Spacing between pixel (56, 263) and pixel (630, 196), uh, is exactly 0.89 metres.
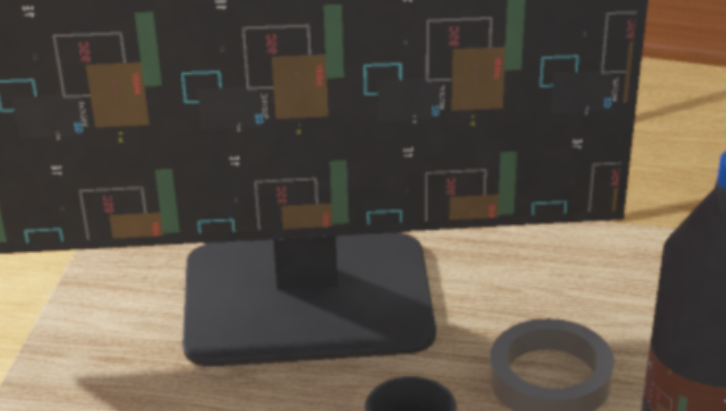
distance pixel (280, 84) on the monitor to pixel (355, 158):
0.07 metres
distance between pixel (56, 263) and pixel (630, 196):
0.89 metres
